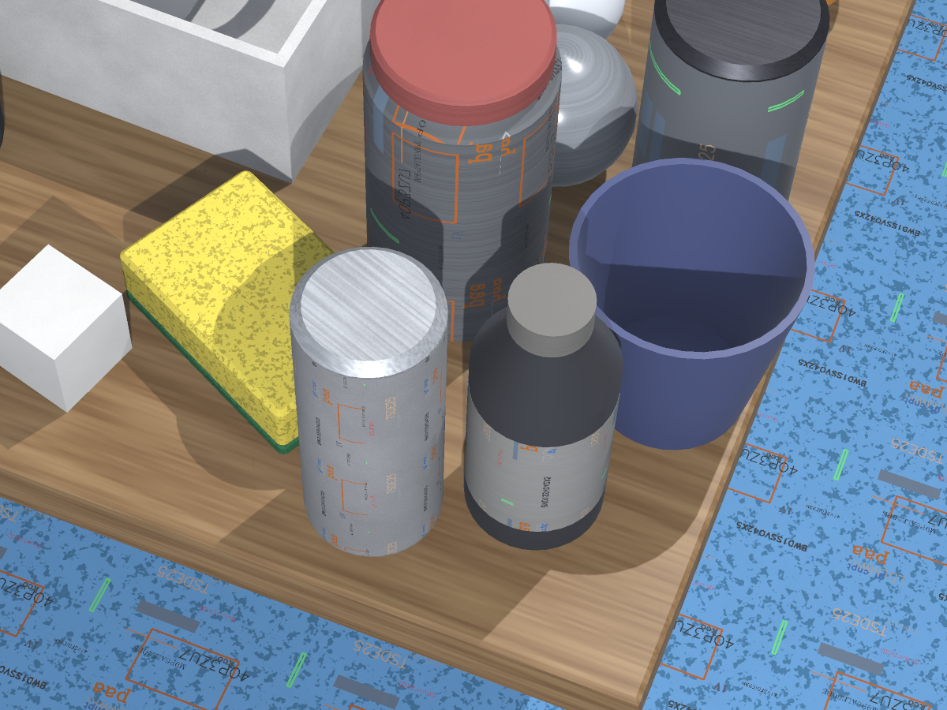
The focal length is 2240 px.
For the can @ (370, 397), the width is 0.052 m.
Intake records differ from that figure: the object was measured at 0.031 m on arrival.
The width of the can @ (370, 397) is 0.031 m.
